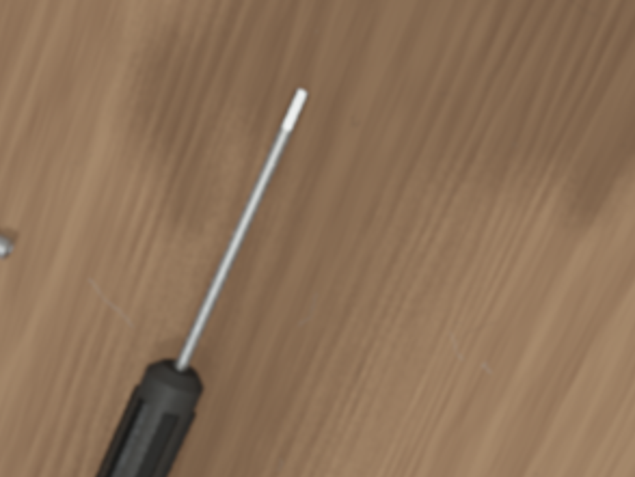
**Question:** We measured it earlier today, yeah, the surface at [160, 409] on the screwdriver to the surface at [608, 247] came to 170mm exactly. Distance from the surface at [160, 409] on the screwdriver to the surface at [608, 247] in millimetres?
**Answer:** 170mm.

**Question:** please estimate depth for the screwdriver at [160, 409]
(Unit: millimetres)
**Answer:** About 268mm.

